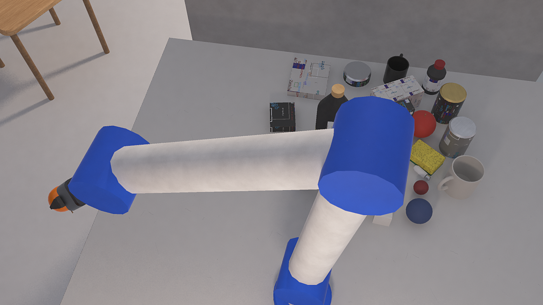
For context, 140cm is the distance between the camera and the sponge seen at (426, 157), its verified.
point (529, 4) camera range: 160.7cm
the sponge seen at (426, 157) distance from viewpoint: 140cm
